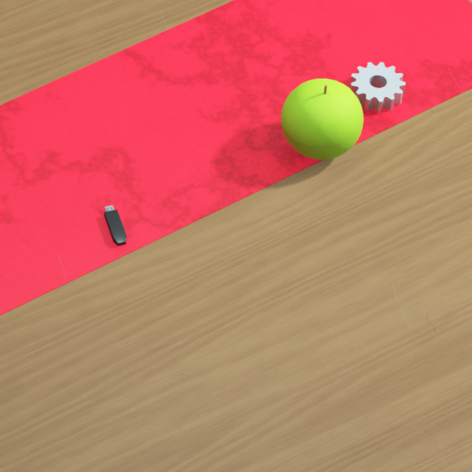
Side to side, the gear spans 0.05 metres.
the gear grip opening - 0.05 metres
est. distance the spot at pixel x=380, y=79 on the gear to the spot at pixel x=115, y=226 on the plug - 0.31 metres
